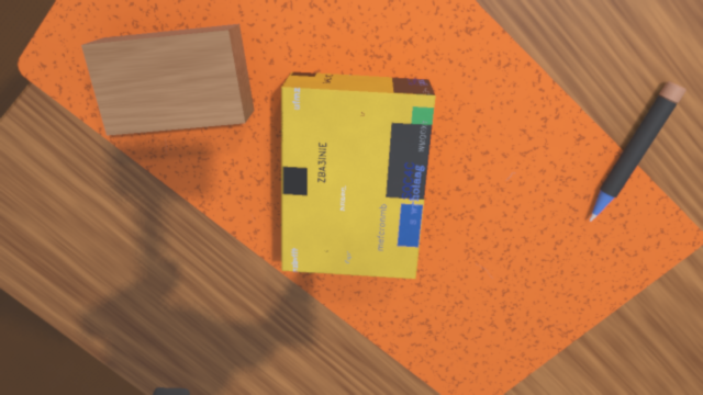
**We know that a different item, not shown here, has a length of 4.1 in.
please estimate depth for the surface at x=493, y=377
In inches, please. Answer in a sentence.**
The camera is separated from the surface at x=493, y=377 by 18.1 in.

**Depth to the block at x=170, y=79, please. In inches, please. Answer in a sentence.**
The range from the camera to the block at x=170, y=79 is 13.5 in.

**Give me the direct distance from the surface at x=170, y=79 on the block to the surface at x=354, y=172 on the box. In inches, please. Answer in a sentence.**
Between the surface at x=170, y=79 on the block and the surface at x=354, y=172 on the box, the distance is 4.8 in.

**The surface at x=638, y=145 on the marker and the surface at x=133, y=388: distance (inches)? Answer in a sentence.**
The straight-line distance between the surface at x=638, y=145 on the marker and the surface at x=133, y=388 is 53 in.

